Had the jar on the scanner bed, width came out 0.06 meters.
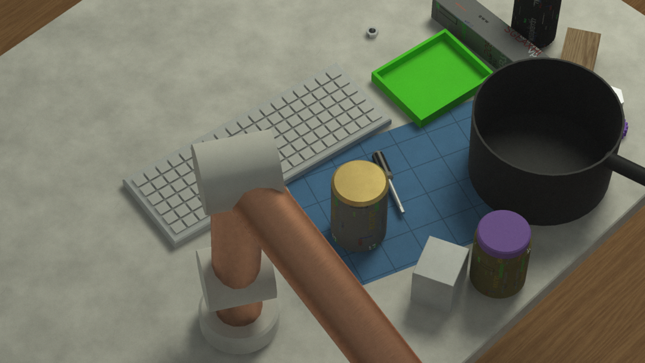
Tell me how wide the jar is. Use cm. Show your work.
Real size = 6.0 cm (as stated)
Answer: 6.0 cm
